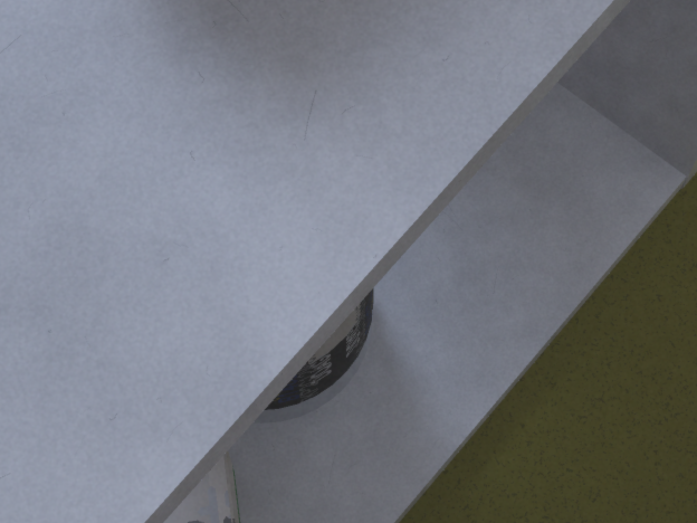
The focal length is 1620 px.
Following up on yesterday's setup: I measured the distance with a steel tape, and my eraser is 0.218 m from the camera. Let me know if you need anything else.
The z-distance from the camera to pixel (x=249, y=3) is 0.273 m.
